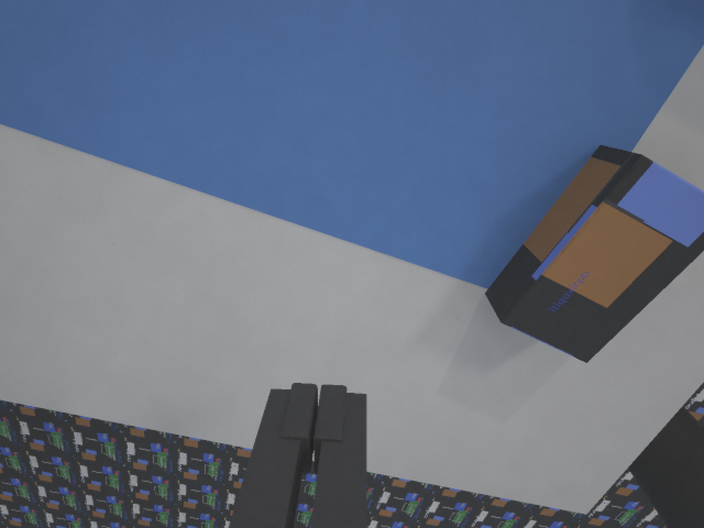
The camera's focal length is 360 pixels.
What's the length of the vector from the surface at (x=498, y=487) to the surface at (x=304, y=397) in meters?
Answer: 0.194
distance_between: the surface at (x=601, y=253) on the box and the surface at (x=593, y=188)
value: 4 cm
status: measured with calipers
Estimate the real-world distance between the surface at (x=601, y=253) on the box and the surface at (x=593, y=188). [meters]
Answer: 0.04
